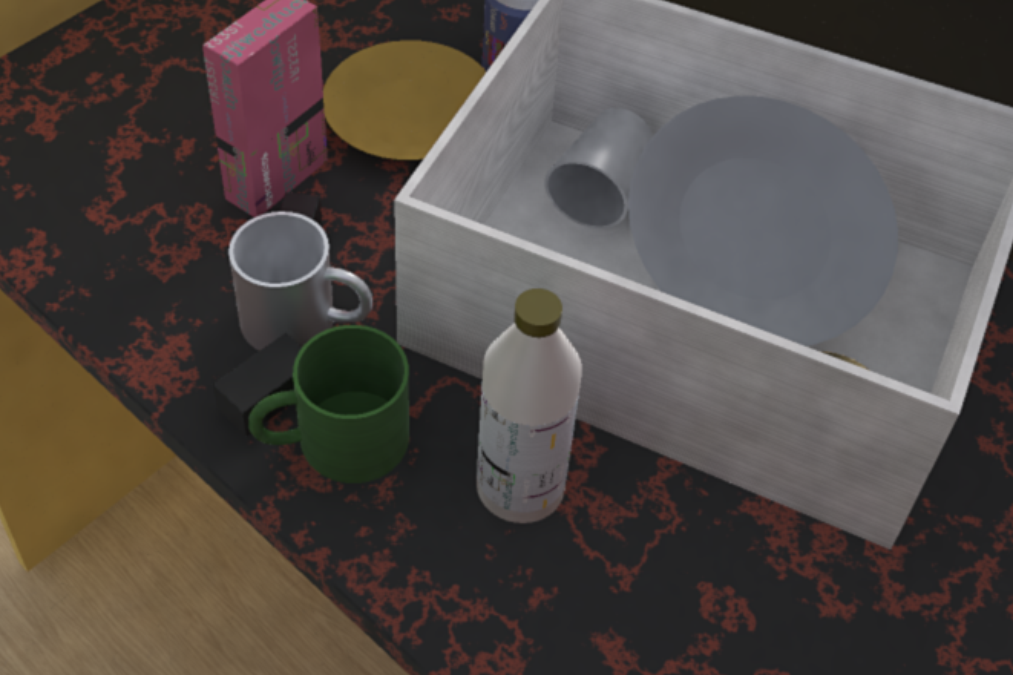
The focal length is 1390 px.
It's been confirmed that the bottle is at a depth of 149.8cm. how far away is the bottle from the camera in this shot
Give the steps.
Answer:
Distance from the camera ≈ 149.8 cm (from the question)
No estimate is needed, so the answer is 149.8 cm.
